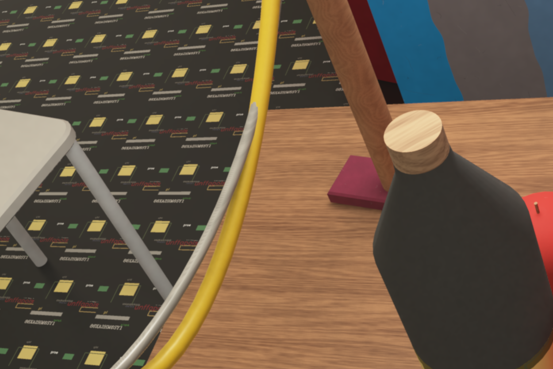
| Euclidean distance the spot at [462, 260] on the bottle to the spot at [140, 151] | 1.93 m |
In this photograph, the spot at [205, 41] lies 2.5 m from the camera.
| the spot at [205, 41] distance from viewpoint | 2.5 m |
